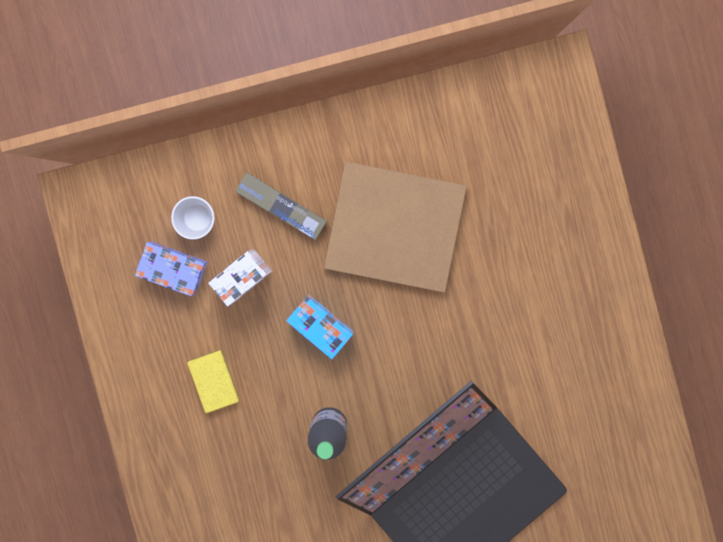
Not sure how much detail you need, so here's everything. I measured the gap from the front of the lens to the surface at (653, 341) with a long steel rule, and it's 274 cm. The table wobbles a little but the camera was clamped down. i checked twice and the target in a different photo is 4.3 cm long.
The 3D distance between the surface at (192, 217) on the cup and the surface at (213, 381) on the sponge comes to 34 cm.
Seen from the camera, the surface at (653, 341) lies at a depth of 274 cm.
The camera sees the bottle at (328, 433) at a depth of 252 cm.
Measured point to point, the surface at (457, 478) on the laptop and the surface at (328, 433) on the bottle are 37 cm apart.
